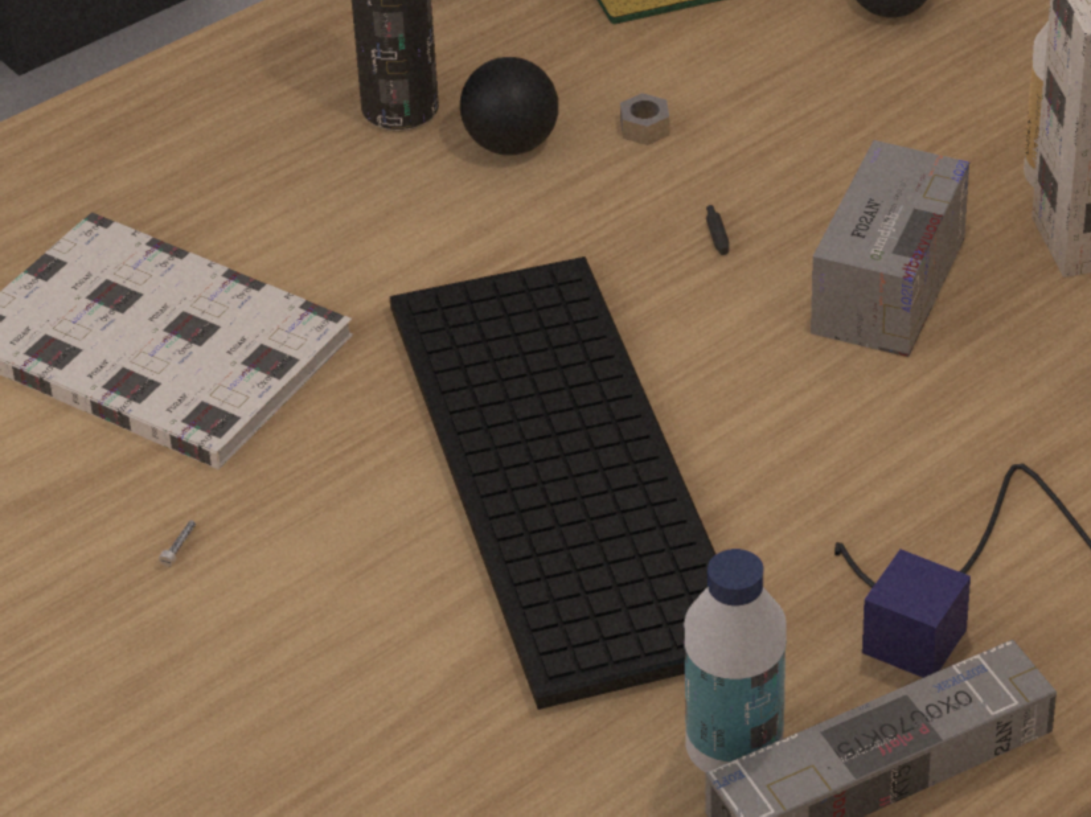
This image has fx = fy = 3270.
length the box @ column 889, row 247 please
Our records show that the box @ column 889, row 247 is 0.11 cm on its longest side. About 14 cm, going by the photo. Is 0.11 cm a typo?
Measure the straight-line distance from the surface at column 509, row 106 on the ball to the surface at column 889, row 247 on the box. Just about 29 cm.
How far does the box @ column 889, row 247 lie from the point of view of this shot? Somewhere near 207 cm.
